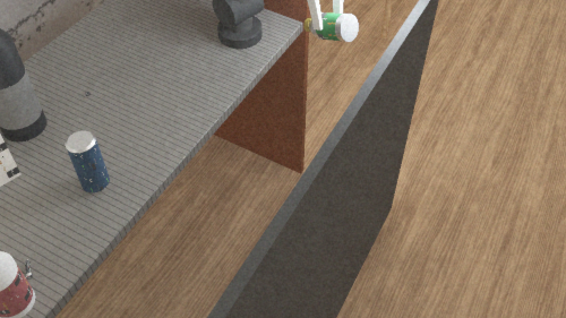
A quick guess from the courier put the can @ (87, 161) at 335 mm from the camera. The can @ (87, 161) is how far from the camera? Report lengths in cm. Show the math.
True size ≈ 5.0 cm
Edge pixels: (74, 166), (101, 157)
Apparent size = √((101 − 74)² + (166 − 157)²) = 28 px
Focal length ≈ 590 px
Depth = focal length × true size ÷ apparent size = 590 × 5.0 ÷ 28 = 105.4 cm
